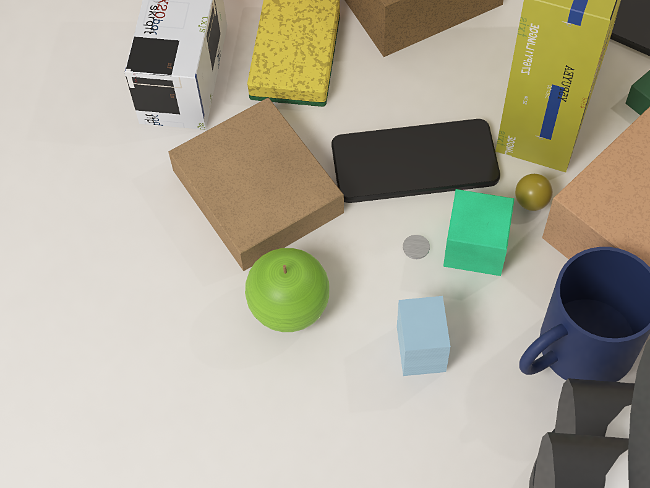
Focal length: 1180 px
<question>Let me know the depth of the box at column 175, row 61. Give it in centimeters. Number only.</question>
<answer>101.2</answer>
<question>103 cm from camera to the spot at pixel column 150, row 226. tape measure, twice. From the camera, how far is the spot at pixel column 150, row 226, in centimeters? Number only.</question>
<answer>103</answer>
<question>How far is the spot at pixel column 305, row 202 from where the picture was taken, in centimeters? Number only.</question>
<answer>99.9</answer>
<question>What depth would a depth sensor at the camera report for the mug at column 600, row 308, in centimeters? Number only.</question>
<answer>97.7</answer>
